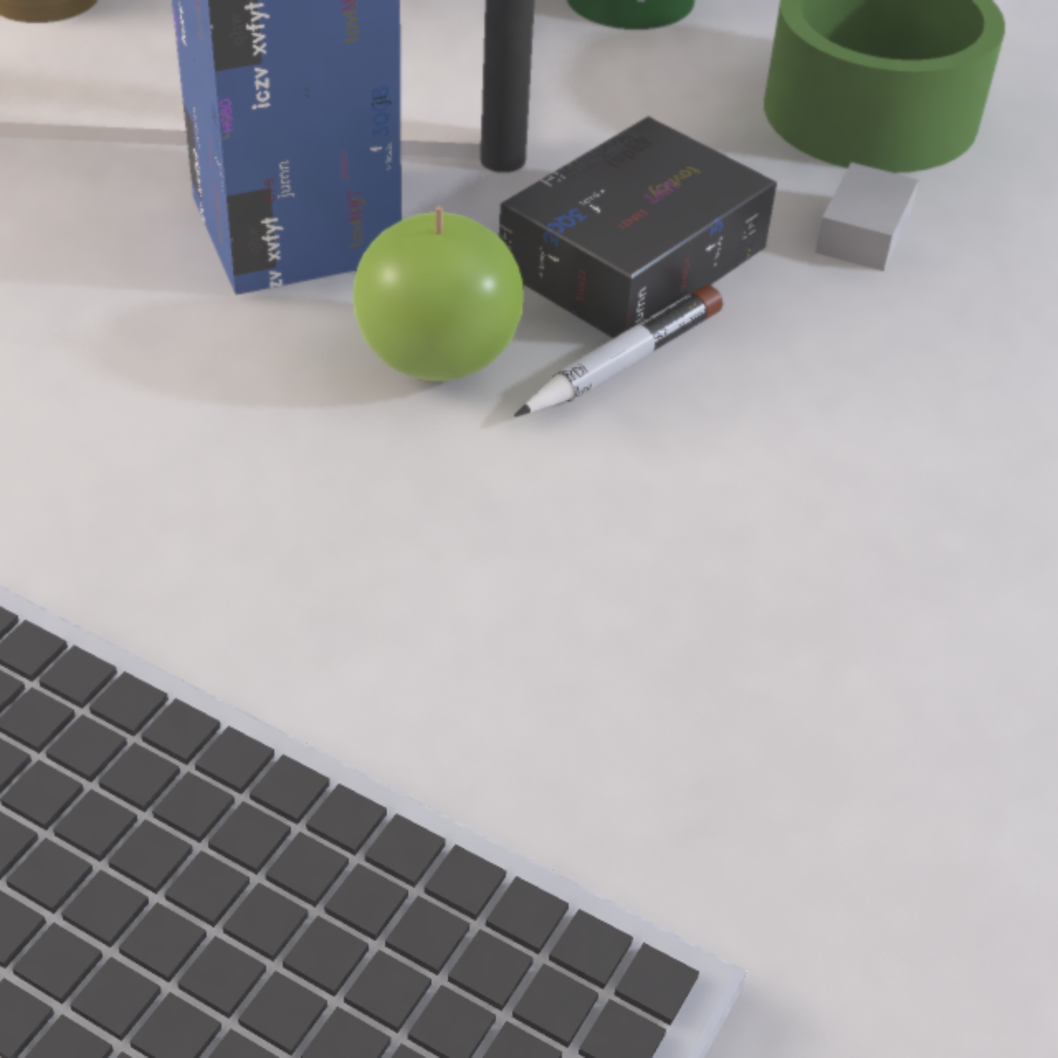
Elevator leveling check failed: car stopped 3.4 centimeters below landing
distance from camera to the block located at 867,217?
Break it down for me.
Real span ≈ 3.0 cm
Endpoints: (828, 206), (903, 226)
Apparent span = √((903 - 828)² + (226 - 206)²) = 78 px
Focal length ≈ 1730 px
Distance = focal length × real span / apparent span = 1730 × 3.0 / 78 = 66.5 cm
